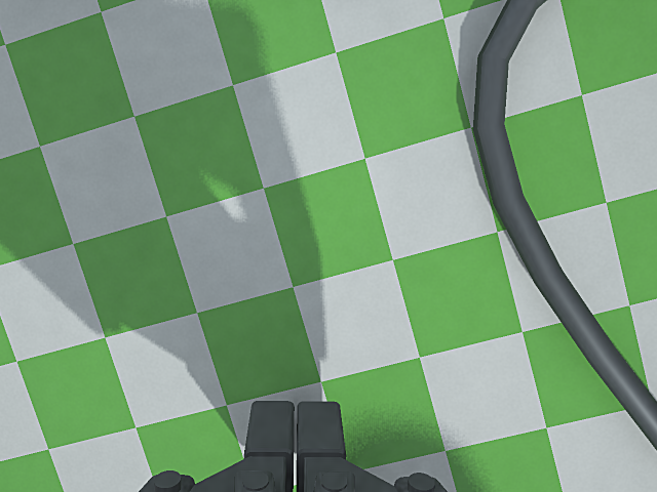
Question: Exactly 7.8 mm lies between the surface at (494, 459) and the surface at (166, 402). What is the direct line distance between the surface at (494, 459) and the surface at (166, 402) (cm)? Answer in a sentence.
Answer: That 7.8 mm doesn't fit this picture. I'd estimate 7.8 centimeters.

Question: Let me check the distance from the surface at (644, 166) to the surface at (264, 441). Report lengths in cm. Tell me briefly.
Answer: Looks like 9.7 centimeters.

